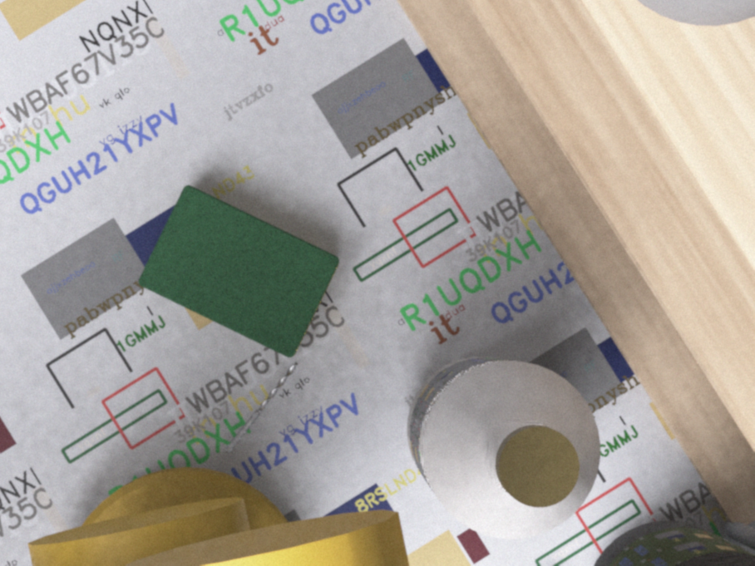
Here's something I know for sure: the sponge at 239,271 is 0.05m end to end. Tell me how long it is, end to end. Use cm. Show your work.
Real size ≈ 5.0 cm (given)
Answer: 5.0 cm
